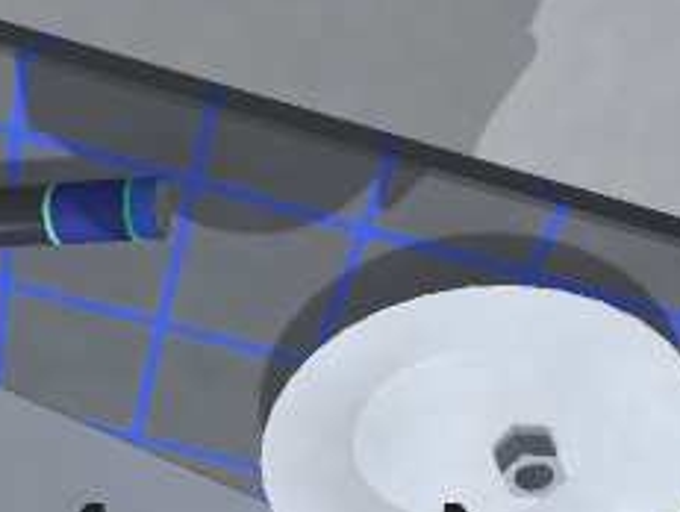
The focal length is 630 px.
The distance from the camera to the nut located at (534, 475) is 23.1 cm.
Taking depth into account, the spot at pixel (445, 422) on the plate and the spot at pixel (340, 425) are 3.7 cm apart.
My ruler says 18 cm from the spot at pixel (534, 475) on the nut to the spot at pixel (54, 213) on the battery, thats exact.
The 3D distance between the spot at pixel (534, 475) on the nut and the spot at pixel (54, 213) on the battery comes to 18 cm.
